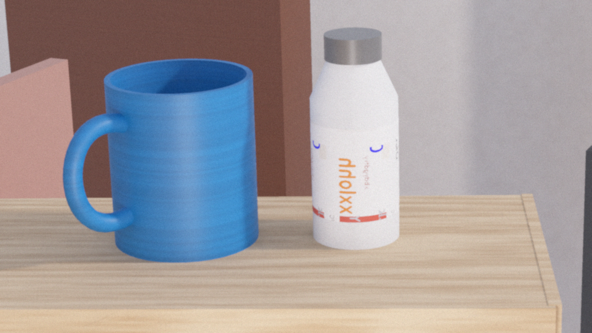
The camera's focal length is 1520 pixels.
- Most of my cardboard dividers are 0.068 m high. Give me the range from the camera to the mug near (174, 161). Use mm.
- 764 mm
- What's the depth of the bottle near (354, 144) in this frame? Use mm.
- 774 mm
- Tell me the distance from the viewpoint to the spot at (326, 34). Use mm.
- 779 mm
